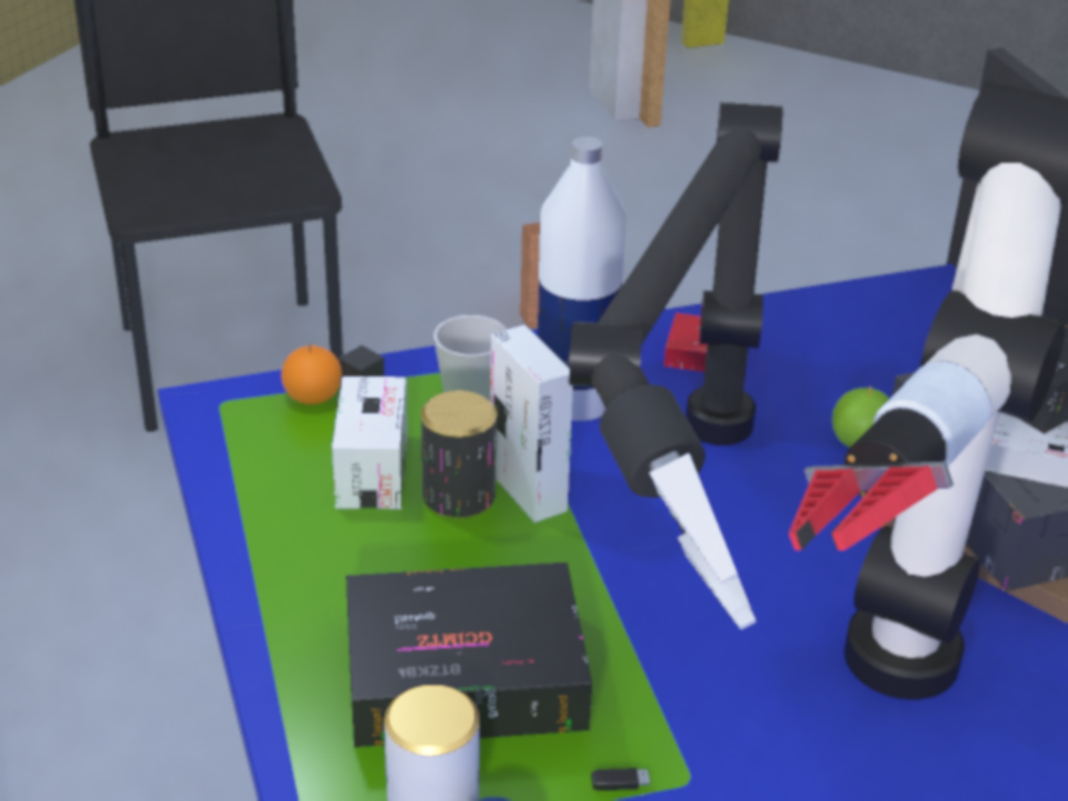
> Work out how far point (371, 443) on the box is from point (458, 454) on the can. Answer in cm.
approx. 9 cm
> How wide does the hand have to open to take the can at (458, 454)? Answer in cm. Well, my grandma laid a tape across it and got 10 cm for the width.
10 cm
